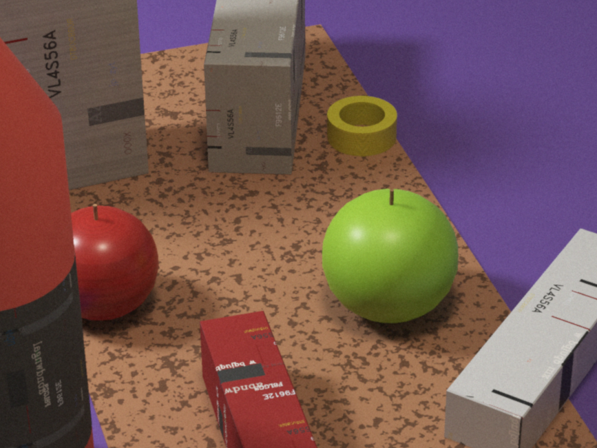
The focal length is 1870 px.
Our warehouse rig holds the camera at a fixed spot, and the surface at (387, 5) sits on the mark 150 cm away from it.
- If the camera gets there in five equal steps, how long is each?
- 30 cm
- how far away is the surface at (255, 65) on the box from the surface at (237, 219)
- 10.4 cm
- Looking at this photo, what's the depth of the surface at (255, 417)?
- 103 cm
